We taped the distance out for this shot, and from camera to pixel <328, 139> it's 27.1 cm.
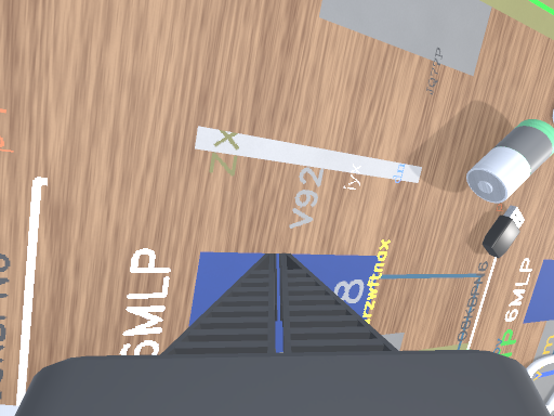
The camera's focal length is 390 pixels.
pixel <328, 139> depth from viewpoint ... 27.1 cm
